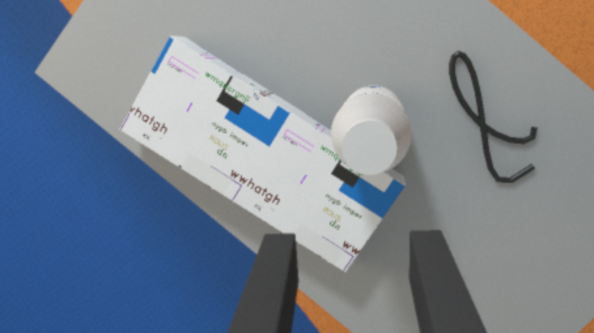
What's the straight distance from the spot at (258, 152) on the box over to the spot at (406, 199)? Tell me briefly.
About 13.4 centimeters, straight-line.
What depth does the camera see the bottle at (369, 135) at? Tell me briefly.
27 centimeters or so.
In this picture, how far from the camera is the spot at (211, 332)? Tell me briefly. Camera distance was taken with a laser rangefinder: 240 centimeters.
Using the given value, 240 centimeters.
